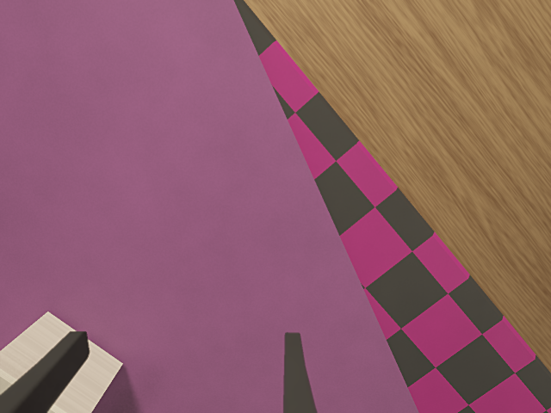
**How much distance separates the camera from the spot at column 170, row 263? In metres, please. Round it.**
~0.19m

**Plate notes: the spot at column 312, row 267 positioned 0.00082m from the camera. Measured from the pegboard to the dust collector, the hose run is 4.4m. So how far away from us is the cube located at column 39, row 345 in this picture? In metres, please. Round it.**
~0.18m

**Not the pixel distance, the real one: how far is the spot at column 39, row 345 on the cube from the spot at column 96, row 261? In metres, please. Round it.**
~0.04m

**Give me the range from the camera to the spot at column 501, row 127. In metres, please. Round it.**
~0.81m

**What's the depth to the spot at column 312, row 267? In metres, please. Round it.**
That 0.00082m doesn't fit this picture. I'd estimate 0.19m.

